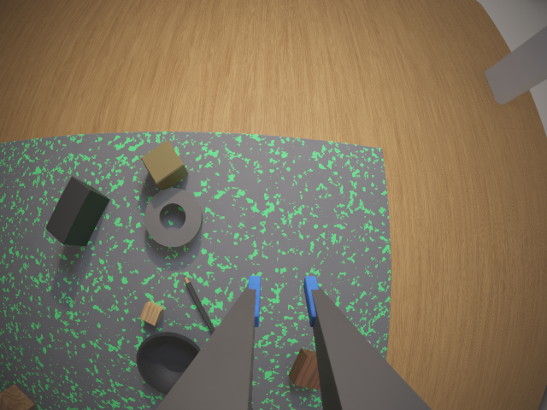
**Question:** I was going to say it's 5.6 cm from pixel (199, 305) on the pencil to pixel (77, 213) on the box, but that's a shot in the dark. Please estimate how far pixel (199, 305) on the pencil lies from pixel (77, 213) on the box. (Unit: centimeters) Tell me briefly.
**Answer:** About 17.6 cm, straight-line.

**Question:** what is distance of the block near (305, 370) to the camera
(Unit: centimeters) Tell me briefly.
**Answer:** Somewhere near 26 cm.

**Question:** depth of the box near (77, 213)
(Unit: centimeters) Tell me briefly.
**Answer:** Looks like 22 cm.

